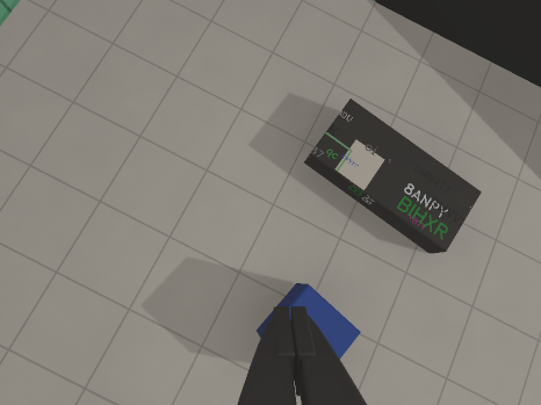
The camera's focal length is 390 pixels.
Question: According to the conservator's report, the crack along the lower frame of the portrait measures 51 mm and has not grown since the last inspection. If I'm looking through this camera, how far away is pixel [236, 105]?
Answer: 270 mm or so.

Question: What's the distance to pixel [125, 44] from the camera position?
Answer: 269 mm.

